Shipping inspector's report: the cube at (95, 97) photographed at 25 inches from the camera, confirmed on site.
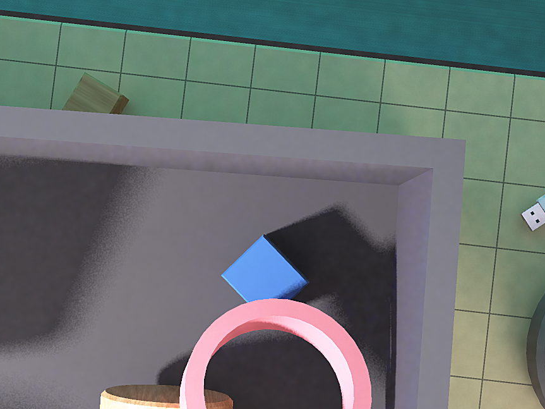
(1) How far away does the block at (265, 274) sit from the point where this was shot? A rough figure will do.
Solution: 24 inches.
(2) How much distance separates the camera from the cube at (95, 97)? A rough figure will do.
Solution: 25 inches.
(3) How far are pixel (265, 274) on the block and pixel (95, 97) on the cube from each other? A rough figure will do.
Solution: 5 inches.
